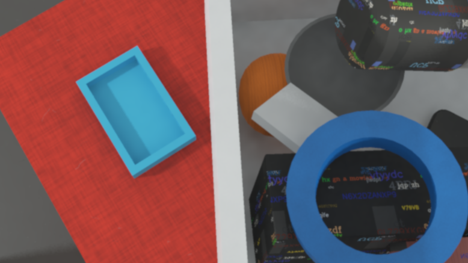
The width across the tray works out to 6.6 cm.
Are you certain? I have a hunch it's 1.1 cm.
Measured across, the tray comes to 6.6 cm.
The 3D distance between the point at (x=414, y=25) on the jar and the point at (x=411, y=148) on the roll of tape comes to 8.3 cm.
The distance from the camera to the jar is 42.4 cm.
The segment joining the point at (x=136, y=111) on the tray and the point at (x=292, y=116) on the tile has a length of 17.2 cm.
